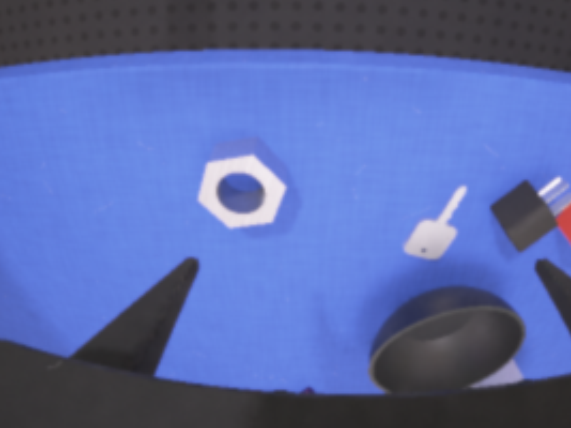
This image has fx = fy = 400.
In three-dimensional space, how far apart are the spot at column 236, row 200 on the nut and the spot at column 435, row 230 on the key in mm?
115

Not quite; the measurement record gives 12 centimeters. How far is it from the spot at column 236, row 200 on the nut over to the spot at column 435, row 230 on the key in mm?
120

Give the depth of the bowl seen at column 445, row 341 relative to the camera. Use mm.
299

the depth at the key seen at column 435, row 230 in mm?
234

